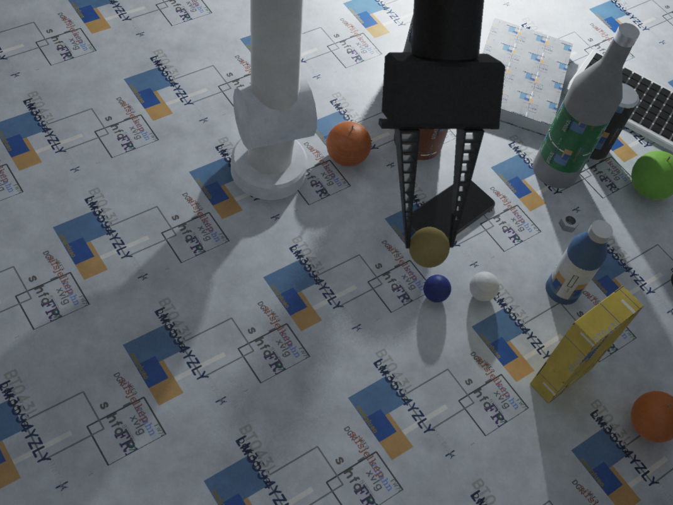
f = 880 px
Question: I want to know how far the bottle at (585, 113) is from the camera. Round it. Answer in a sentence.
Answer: The camera is 1.28 m from the bottle at (585, 113).

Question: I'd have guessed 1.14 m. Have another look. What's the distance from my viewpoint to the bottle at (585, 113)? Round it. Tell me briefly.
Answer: About 1.28 m from the camera.

